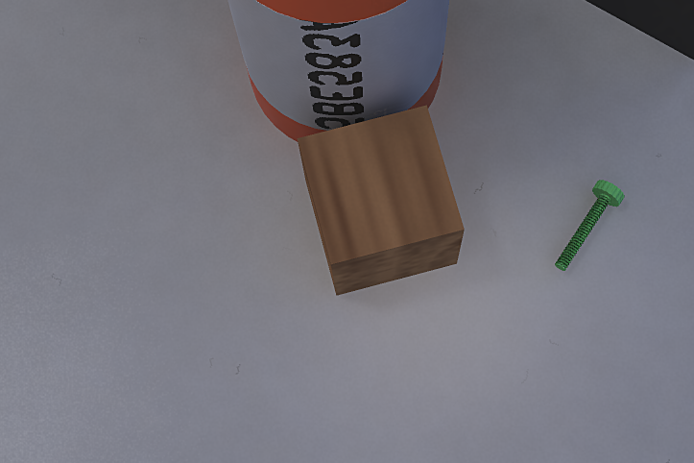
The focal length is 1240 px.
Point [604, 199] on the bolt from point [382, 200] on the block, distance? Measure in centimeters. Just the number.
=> 5.7
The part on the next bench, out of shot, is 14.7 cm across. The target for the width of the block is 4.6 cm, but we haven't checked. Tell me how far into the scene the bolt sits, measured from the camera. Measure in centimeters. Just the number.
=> 28.6
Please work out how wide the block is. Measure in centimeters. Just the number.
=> 2.9
